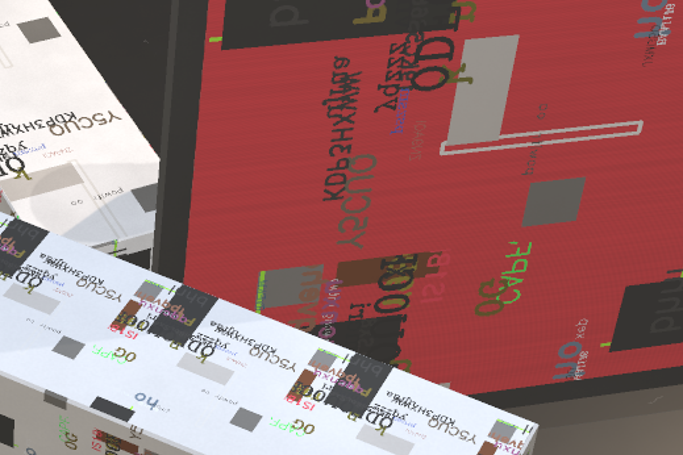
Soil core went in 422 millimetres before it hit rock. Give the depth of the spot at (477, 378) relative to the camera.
893 millimetres.
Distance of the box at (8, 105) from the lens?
1088 millimetres.
